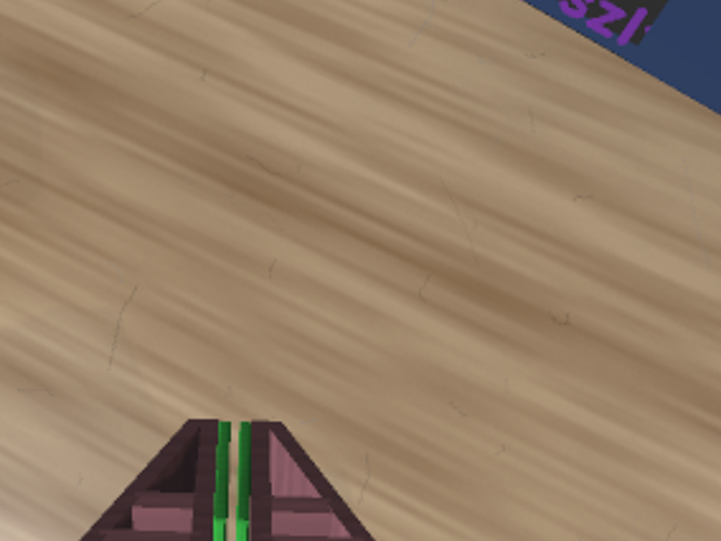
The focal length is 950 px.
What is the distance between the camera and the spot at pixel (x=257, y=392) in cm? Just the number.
21.1
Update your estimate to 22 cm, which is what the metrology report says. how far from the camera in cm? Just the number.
22
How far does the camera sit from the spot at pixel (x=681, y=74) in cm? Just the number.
22.4
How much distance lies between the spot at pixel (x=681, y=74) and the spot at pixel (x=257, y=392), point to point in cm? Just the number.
12.1
